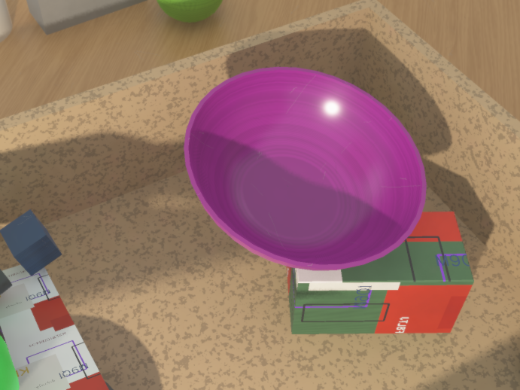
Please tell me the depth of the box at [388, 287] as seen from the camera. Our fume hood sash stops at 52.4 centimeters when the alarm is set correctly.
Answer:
The depth is 47.2 centimeters.
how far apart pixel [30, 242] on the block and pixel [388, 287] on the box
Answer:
The distance is about 24.8 centimeters.
